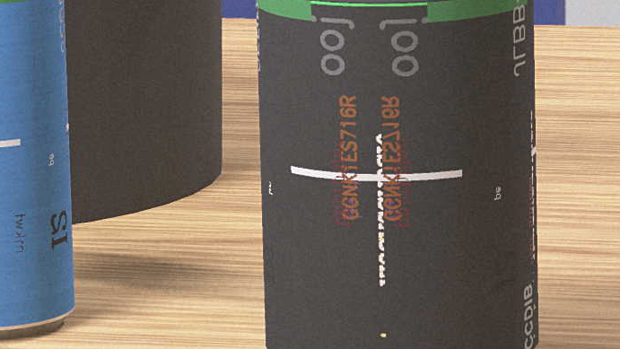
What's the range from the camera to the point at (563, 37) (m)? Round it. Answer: 1.9 metres
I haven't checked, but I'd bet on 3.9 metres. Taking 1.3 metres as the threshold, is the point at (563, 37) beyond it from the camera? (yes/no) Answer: Yes
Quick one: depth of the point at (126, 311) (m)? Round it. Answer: 1.5 metres
